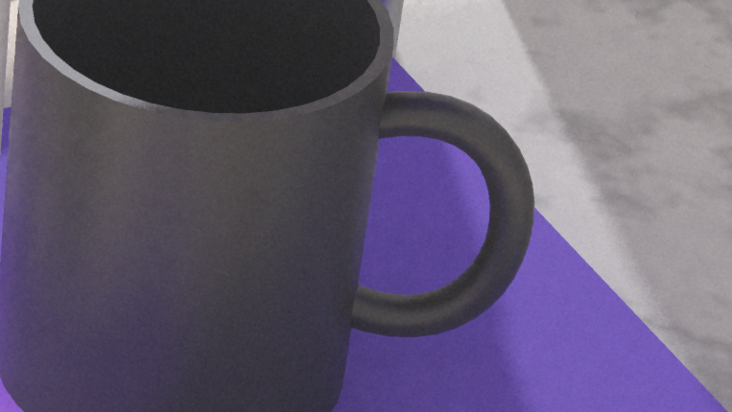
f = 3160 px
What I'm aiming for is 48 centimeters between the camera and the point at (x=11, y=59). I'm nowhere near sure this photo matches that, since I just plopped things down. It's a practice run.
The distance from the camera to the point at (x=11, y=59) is 85 centimeters.
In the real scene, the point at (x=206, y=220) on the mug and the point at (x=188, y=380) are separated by 4 centimeters, point to point.
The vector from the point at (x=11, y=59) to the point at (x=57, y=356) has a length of 17 centimeters.
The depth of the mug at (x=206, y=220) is 66 centimeters.
